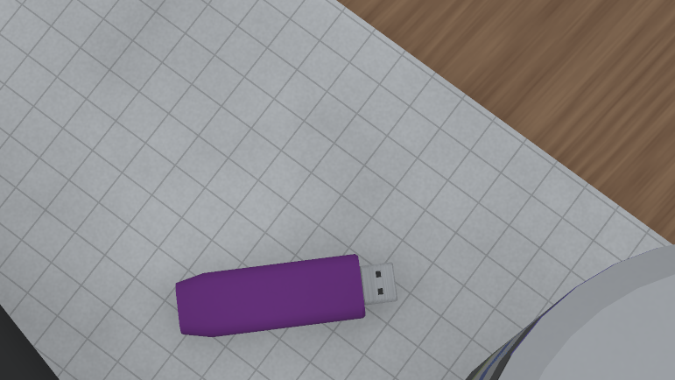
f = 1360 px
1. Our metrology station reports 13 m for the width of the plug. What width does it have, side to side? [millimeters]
That 13 m doesn't fit this picture. I'd estimate 13 millimetres.
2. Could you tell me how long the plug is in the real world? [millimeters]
It's 45 millimetres long.
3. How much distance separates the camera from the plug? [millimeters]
Approximately 281 millimetres.
